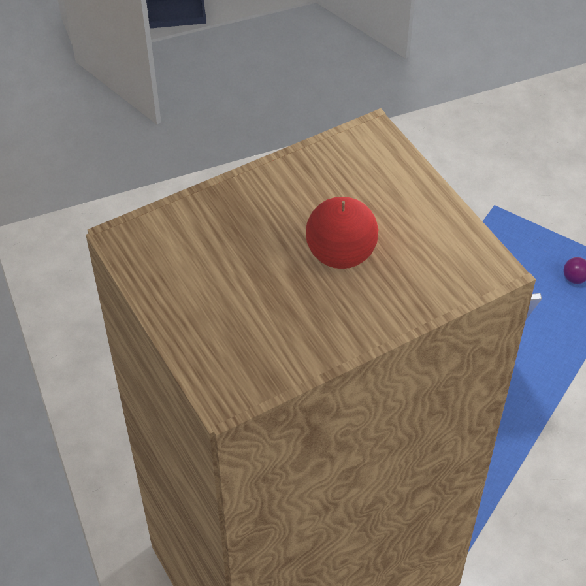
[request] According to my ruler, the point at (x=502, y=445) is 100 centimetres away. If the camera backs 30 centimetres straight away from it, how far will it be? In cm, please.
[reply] 130
